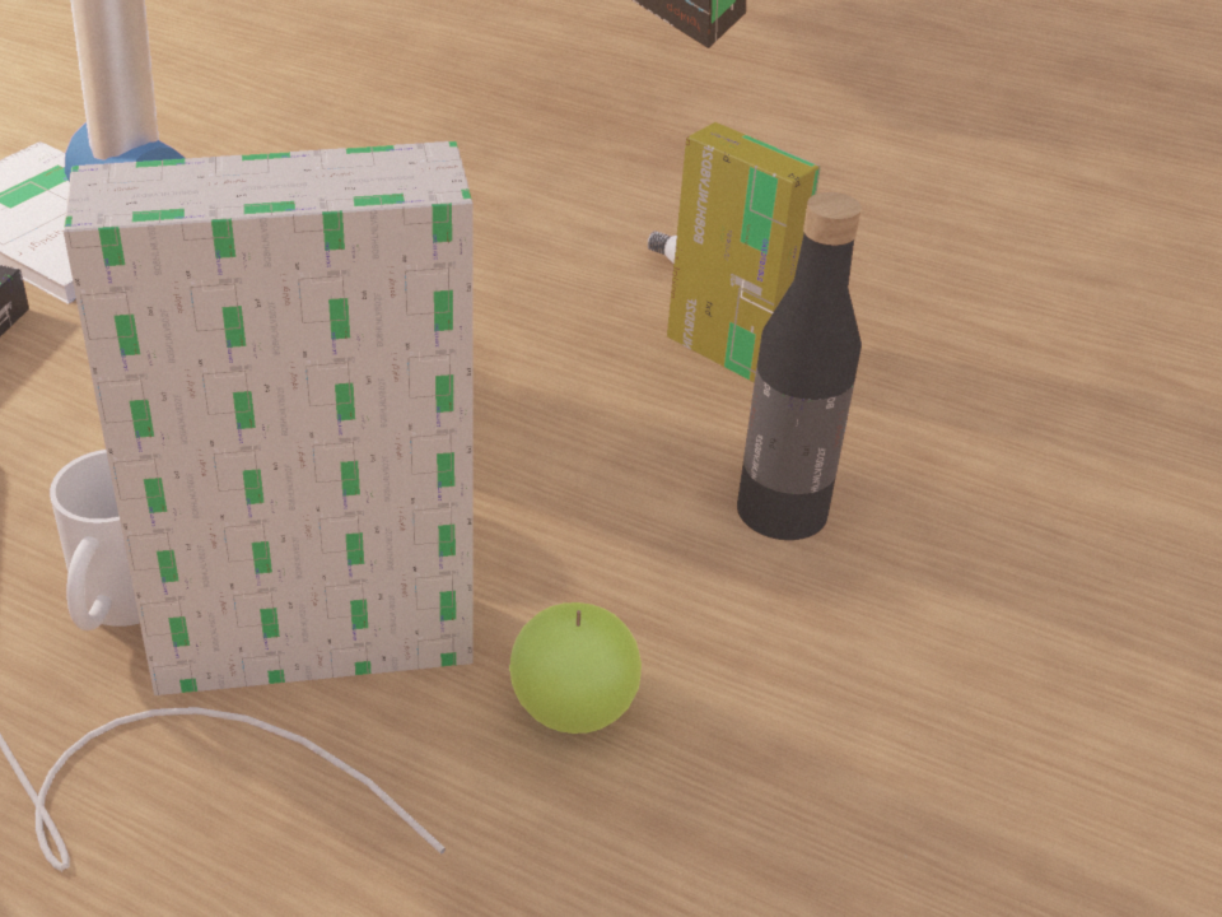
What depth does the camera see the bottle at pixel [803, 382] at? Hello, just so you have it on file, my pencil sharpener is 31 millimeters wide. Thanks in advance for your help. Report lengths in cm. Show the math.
Real size ~ 5.9 cm
Edges: (757, 358), (856, 373)
Apparent size = sqrt((856 - 757)**2 + (373 - 358)**2) = 100 px
Focal length ~ 1530 px
Distance from the camera = focal length * real size / apparent size = 1530 * 5.9 / 100 = 90.3 cm
